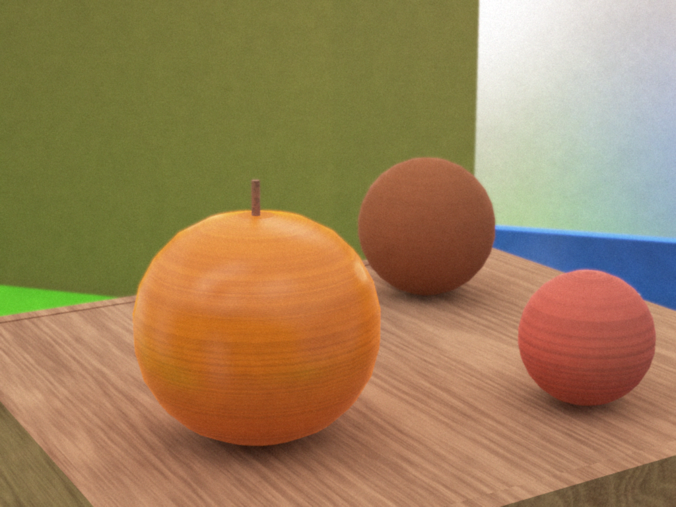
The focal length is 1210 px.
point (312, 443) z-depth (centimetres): 35.6
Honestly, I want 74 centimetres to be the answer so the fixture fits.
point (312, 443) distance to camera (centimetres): 35.6
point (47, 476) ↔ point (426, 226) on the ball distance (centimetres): 18.6
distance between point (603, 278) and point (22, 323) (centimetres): 22.4
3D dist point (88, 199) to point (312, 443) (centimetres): 443.1
